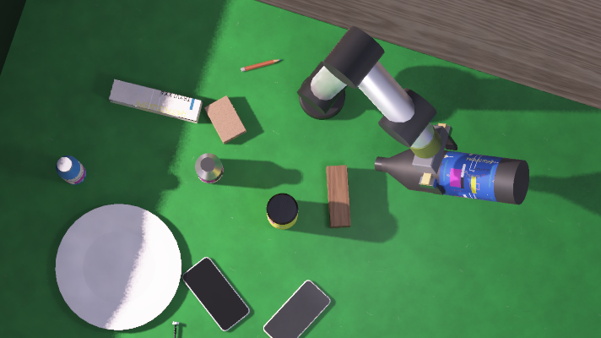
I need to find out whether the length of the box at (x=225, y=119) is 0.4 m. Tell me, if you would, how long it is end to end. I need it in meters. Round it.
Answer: 0.1 m.
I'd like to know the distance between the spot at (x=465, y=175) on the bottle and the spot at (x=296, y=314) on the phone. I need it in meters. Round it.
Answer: 0.5 m.
